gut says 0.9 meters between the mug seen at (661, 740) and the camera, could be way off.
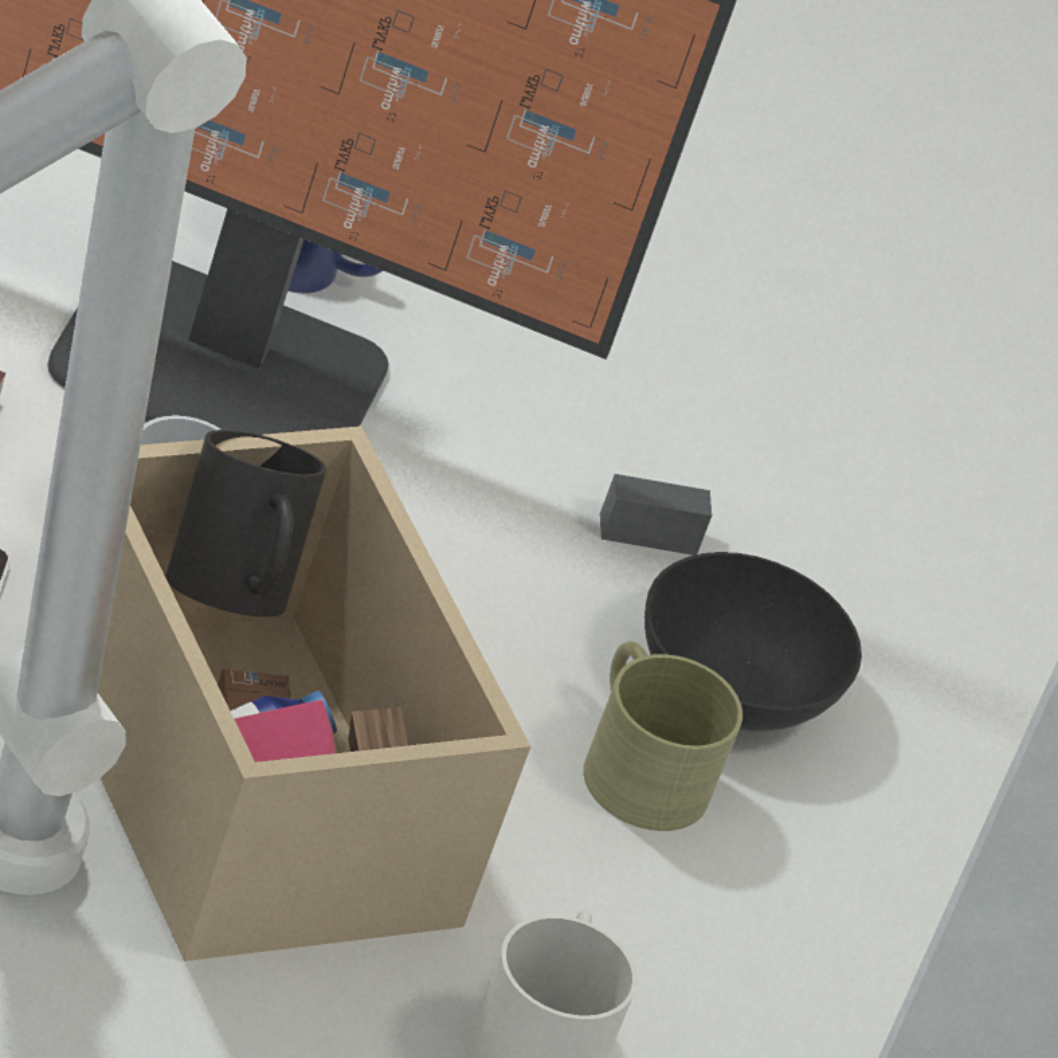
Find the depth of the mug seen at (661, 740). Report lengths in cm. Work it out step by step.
Actual size ~ 8.8 cm
Edge pixels: (599, 723), (724, 762)
Size in the image = sqrt((724 - 599)**2 + (762 - 723)**2) = 131 px
Focal length ~ 5800 px
Depth = focal length * actual size / size in the image = 5800 * 8.8 / 131 = 389.6 cm
